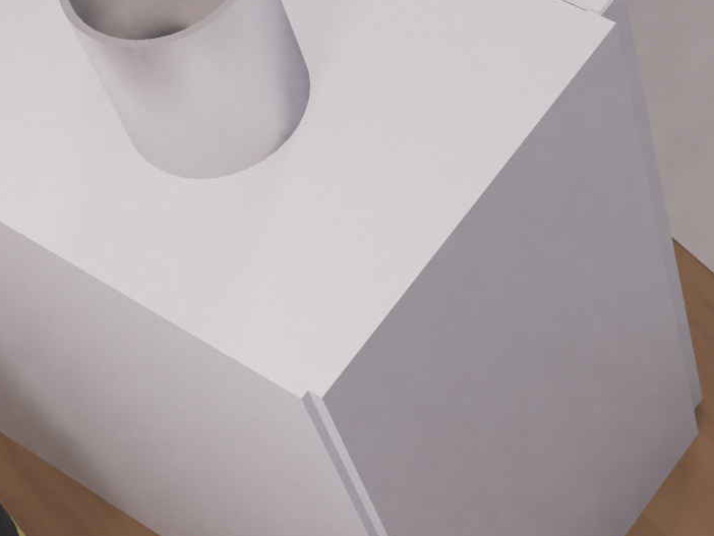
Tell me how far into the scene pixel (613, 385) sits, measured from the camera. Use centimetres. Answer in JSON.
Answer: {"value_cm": 93.7}
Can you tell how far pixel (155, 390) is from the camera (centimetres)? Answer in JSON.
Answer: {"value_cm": 85.7}
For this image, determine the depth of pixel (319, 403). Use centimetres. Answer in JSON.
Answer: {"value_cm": 74.7}
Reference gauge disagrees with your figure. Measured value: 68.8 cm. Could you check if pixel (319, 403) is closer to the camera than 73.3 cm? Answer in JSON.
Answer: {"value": true}
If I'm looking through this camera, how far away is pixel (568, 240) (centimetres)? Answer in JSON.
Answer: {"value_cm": 77.3}
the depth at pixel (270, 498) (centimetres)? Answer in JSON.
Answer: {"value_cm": 81}
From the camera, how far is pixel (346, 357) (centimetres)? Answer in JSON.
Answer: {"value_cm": 68.8}
